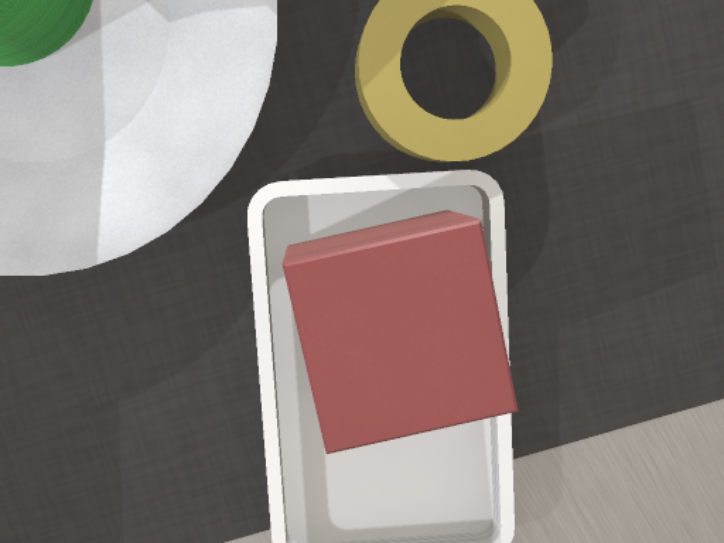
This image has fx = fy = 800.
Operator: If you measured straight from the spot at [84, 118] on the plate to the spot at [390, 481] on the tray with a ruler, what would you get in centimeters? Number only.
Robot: 15
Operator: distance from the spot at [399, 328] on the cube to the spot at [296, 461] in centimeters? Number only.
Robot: 7.9
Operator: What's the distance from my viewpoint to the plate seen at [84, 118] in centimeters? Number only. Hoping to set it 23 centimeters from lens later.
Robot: 24
